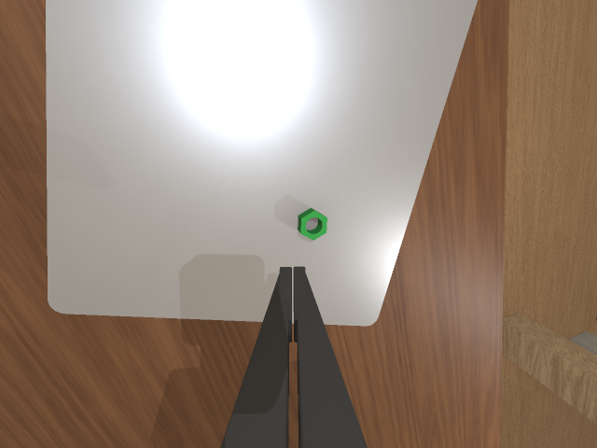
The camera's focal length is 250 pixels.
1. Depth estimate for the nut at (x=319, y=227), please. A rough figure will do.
18 cm
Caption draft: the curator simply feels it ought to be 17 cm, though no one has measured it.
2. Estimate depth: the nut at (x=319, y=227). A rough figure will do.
18 cm
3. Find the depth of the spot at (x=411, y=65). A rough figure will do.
17 cm
